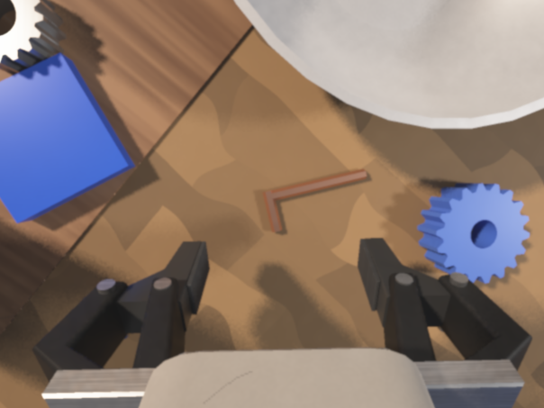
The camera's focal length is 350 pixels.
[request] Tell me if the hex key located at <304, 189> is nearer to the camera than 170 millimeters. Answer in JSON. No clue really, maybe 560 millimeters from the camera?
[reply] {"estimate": true}
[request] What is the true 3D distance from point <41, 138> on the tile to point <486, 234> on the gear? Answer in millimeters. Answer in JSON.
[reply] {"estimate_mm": 184}
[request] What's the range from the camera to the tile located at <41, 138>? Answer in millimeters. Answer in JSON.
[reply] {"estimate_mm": 132}
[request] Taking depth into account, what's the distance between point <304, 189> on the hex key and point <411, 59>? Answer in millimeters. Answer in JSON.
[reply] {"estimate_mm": 69}
